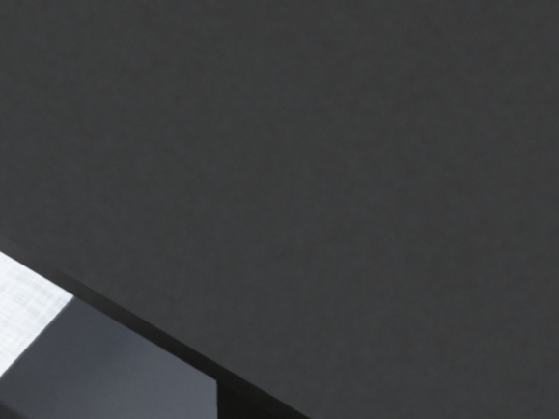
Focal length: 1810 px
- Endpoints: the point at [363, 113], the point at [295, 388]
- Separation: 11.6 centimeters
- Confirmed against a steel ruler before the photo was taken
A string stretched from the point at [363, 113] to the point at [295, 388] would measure 11.6 centimeters.
